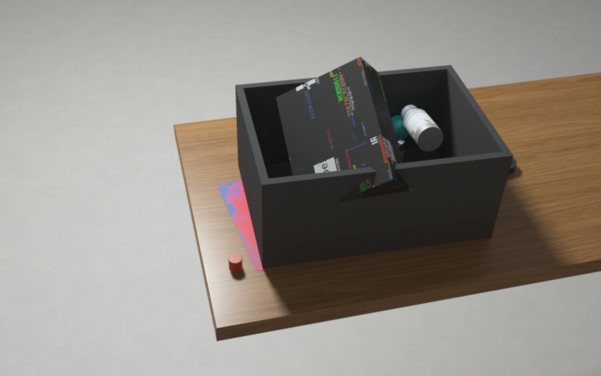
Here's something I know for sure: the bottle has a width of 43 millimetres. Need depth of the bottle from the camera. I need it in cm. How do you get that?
Real size ≈ 4.3 cm (from the question)
Edge pixels: (410, 136), (431, 119)
Size in pixels = √((431 − 410)² + (136 − 119)²) = 27 px
Focal length ≈ 740 px
Depth = focal length × real size / size in pixels = 740 × 4.3 / 27 = 117.9 cm
